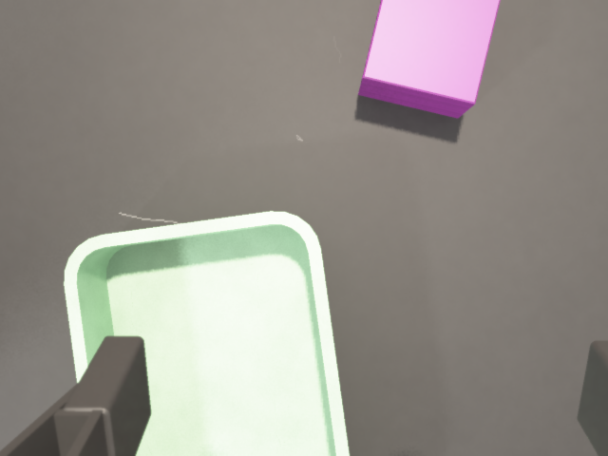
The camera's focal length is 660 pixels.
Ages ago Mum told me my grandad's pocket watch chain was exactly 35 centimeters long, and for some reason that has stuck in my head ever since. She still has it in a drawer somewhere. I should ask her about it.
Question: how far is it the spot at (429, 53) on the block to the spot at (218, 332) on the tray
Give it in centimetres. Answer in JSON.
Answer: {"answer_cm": 19.1}

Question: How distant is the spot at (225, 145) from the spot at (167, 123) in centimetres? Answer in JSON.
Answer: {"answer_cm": 3.6}

